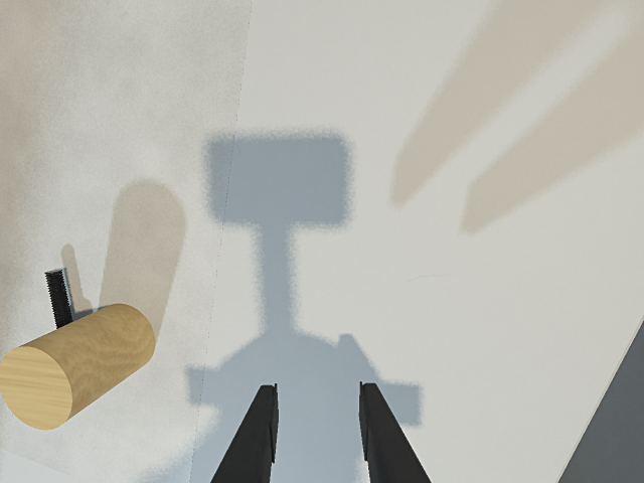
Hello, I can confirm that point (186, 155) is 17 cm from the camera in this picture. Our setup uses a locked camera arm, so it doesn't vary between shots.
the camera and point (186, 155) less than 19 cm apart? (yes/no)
Yes

